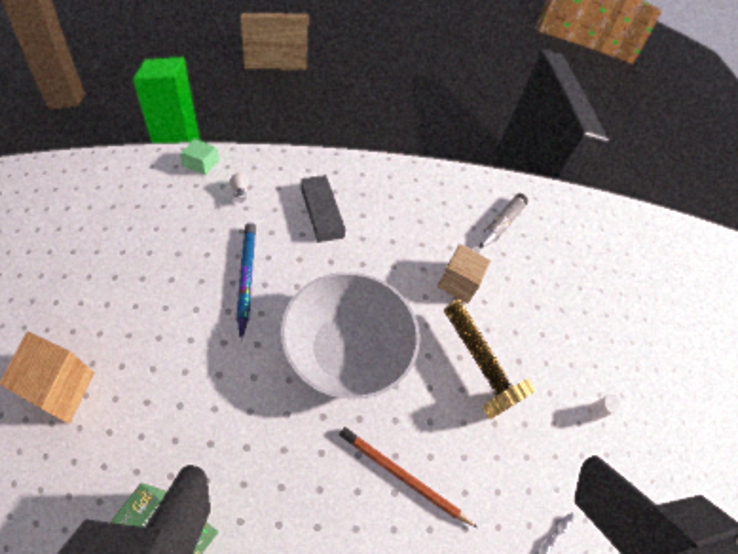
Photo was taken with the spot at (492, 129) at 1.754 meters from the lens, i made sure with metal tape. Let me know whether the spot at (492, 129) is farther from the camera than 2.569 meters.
No
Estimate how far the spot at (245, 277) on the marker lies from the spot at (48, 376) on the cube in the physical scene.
0.163 meters
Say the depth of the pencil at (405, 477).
0.281 meters
